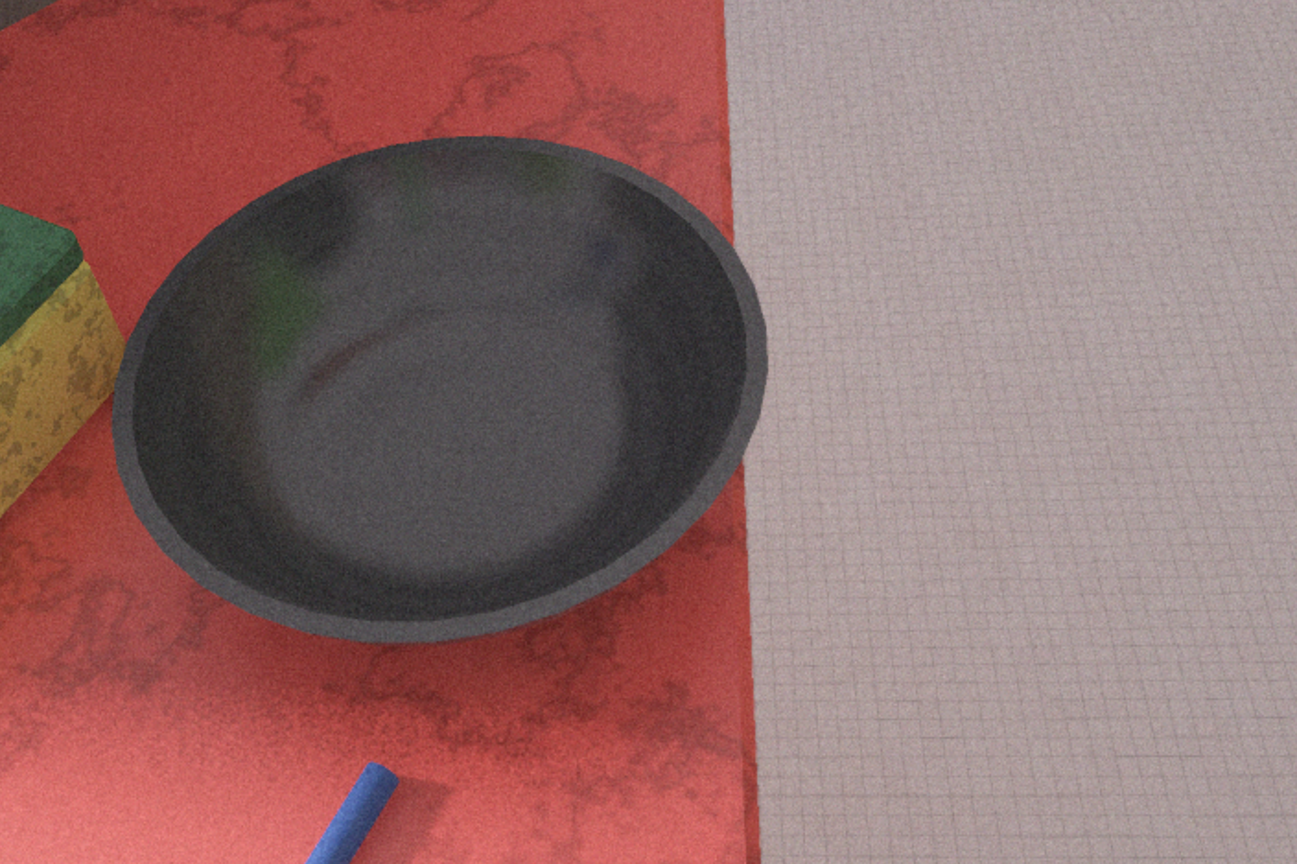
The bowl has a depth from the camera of 9.7in.
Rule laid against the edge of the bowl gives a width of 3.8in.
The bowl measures 3.8in across.
